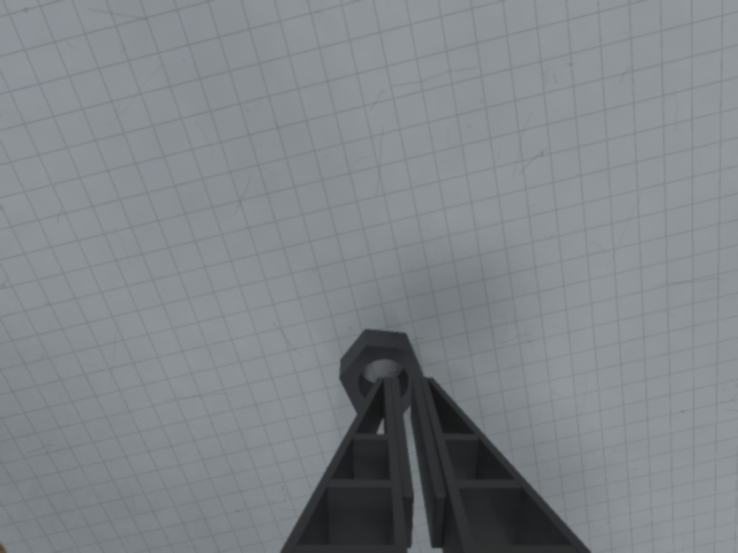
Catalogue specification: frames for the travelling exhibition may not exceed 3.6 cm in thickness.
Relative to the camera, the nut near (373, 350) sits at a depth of 12.5 cm.
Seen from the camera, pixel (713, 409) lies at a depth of 15.2 cm.
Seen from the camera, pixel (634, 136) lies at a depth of 12.3 cm.
